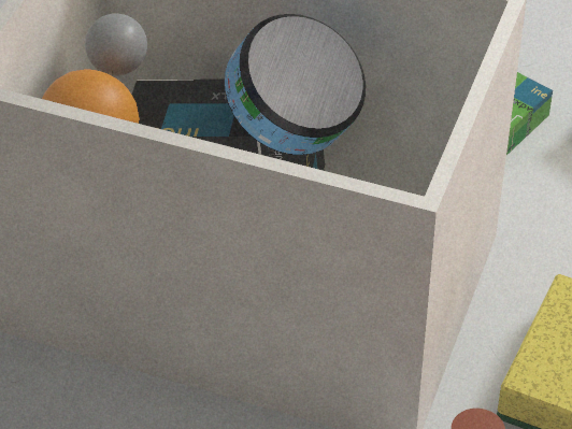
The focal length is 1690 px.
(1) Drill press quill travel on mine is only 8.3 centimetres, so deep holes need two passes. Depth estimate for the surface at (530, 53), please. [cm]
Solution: About 135 centimetres.
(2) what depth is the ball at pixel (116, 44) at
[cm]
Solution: About 107.4 centimetres.
